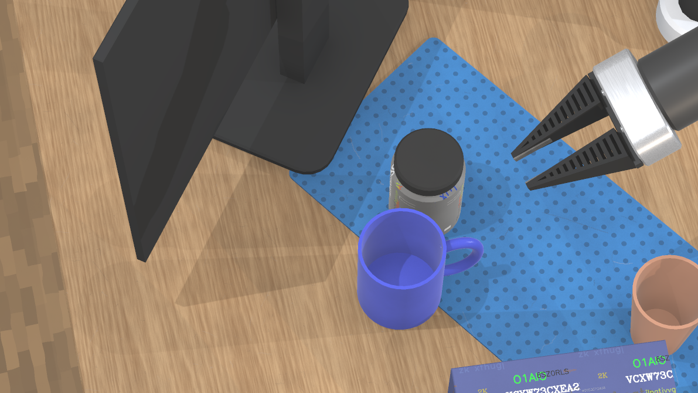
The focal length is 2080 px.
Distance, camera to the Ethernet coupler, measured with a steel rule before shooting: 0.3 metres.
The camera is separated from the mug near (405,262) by 1.9 metres.
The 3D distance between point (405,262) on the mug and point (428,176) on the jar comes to 0.1 metres.
